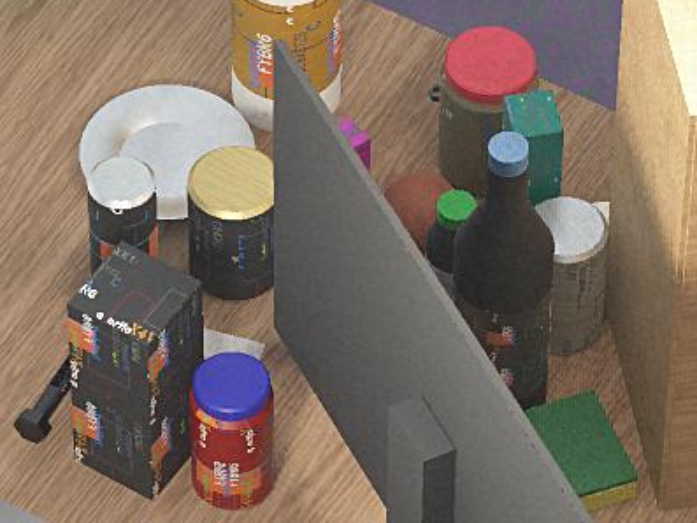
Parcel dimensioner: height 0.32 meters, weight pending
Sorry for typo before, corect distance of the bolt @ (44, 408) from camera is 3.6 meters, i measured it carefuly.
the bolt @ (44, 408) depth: 3.6 meters.
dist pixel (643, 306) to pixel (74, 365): 0.34 meters.
